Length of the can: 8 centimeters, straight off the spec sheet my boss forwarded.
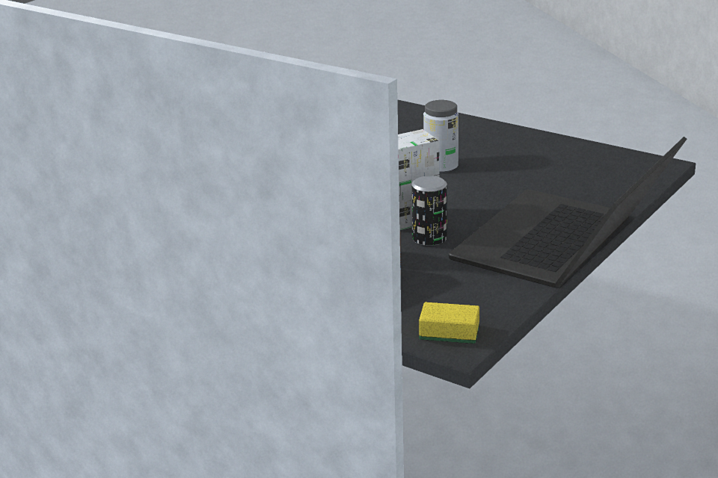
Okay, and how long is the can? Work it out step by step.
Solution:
True span ≈ 8.0 cm (from the question)
Answer: 8.0 cm
